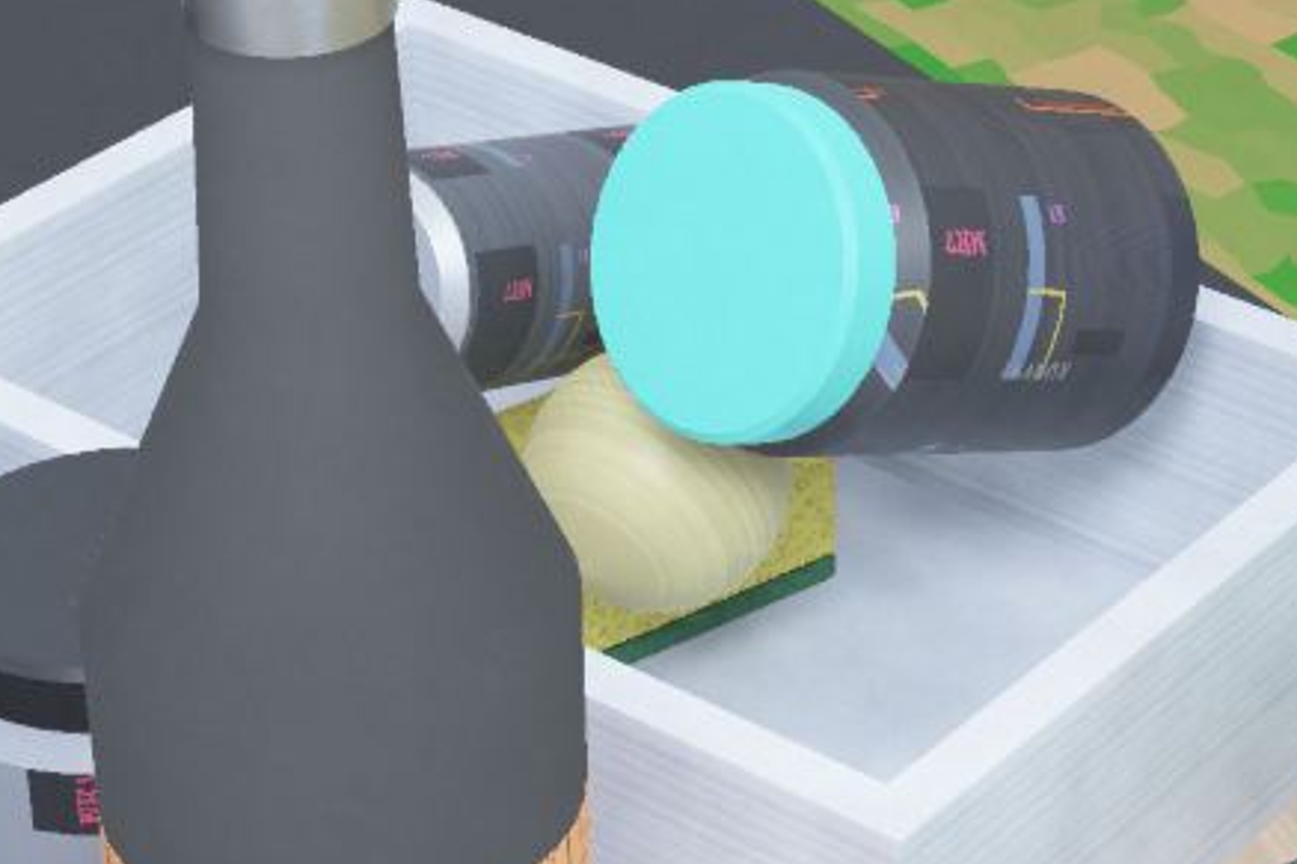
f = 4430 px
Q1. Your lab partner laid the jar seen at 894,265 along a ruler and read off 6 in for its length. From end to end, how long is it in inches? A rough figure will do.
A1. 6 in

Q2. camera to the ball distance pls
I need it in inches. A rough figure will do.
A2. ~42 in

